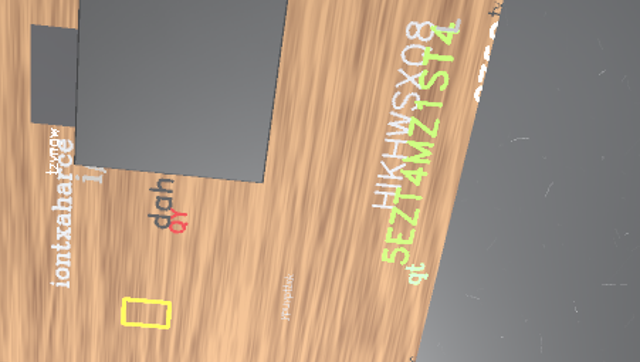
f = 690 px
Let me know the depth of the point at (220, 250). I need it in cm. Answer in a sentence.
The range from the camera to the point at (220, 250) is 40 cm.
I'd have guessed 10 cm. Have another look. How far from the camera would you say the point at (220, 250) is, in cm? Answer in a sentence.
The point at (220, 250) is at a depth of 40 cm.
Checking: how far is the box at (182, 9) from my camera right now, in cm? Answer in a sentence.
The depth of the box at (182, 9) is 26 cm.
